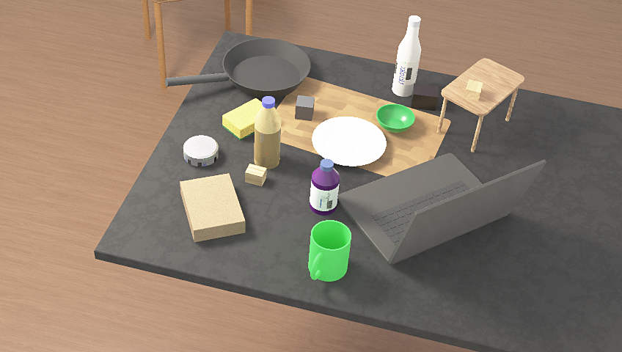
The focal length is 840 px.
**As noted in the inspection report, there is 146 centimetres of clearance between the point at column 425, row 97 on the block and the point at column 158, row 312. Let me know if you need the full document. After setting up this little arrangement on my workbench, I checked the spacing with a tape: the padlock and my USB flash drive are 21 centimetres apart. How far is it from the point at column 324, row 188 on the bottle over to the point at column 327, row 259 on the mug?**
I get 24 centimetres.

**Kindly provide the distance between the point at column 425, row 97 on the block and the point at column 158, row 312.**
The answer is 146 centimetres.

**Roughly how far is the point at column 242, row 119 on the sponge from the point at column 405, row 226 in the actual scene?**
It comes to 62 centimetres.

